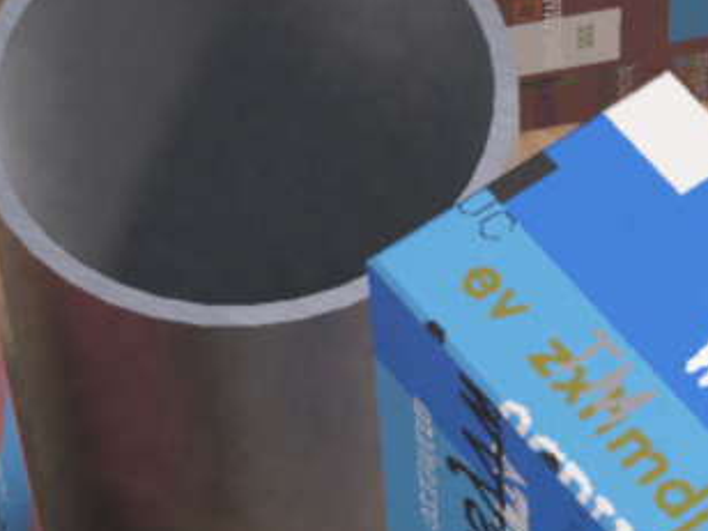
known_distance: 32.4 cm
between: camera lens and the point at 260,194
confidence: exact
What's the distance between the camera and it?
32.4 cm.
